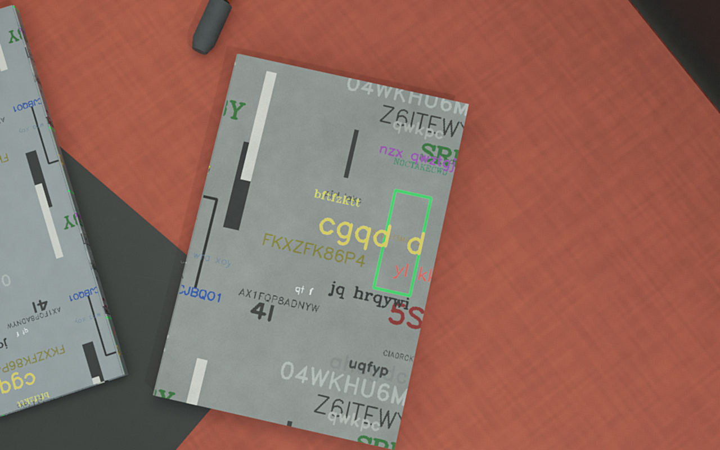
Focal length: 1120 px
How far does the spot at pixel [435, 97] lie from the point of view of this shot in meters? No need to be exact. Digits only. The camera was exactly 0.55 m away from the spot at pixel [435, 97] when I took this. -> 0.55
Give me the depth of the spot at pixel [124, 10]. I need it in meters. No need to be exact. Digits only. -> 0.57
